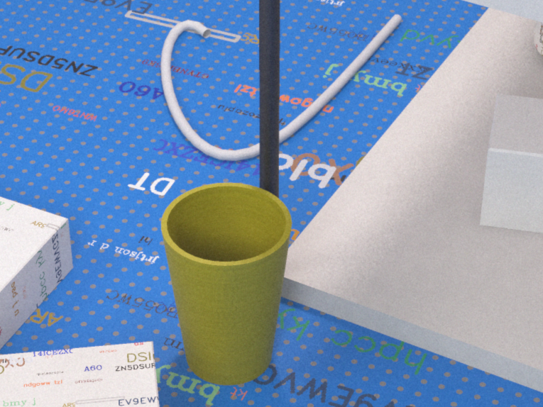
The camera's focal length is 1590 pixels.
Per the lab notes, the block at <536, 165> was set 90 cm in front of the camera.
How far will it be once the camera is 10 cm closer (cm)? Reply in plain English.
That comes to 80 cm.

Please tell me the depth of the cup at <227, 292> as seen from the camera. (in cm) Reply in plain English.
The distance between the lens and the cup at <227, 292> is 80.3 cm.

